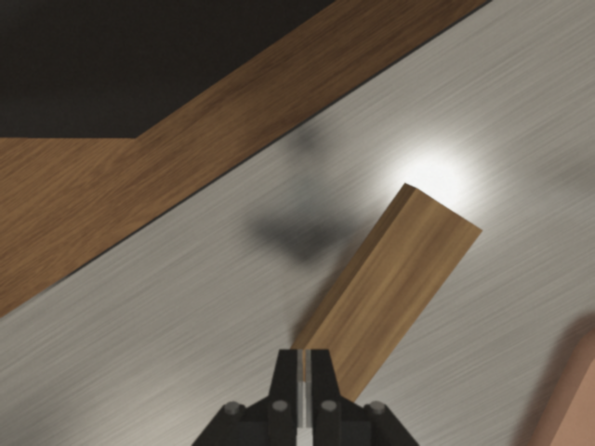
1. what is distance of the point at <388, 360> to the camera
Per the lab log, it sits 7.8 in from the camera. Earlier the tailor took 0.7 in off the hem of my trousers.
7.8 in.
